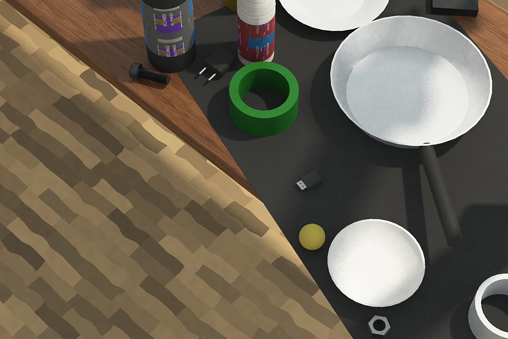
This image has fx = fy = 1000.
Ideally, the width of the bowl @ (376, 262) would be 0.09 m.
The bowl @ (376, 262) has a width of 0.13 m.
